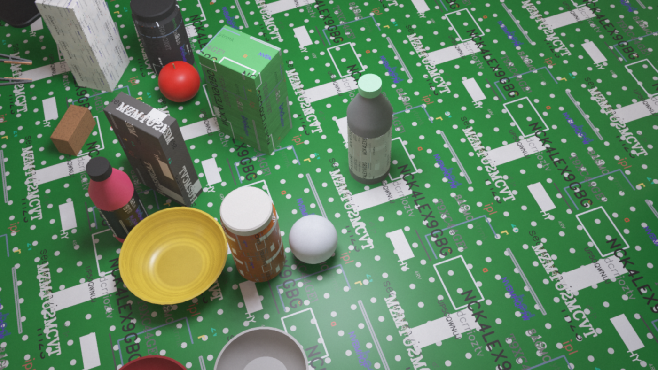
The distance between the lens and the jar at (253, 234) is 82 centimetres.
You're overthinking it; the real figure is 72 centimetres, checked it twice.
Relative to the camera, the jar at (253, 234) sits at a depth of 72 centimetres.
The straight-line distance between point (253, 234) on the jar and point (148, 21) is 37 centimetres.
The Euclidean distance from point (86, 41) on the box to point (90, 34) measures 1 centimetre.
